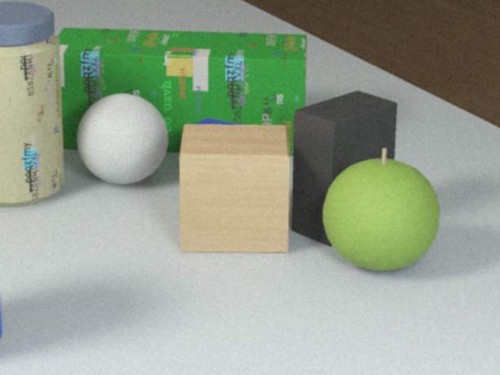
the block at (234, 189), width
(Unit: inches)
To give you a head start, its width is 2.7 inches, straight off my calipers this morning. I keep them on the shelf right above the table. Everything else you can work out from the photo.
2.7
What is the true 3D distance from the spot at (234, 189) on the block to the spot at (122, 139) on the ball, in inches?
4.8
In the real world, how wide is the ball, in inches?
2.4
